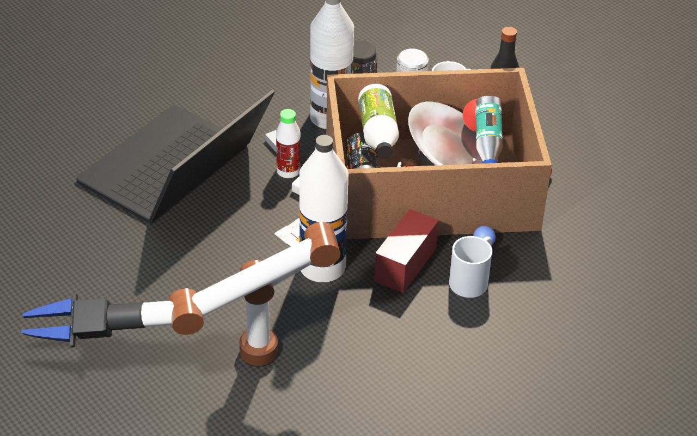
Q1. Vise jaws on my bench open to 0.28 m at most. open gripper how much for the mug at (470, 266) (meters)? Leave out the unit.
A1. 0.07

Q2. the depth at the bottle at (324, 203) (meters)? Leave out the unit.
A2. 2.6

